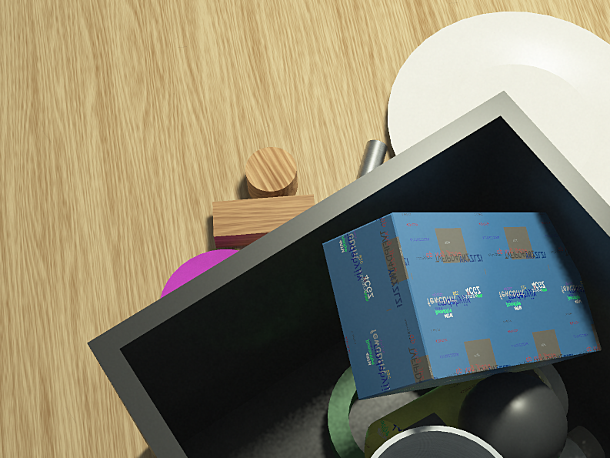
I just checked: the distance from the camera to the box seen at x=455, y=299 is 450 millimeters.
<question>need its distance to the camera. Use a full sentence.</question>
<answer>The box seen at x=455, y=299 sits 450 millimeters from the camera.</answer>
